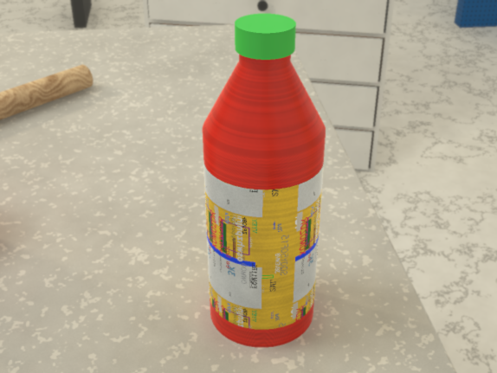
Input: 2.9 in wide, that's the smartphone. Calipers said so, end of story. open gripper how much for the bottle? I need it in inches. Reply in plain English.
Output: Maybe 2.5 in.
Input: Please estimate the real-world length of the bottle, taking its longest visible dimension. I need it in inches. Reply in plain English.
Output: 7.6 in, roughly.
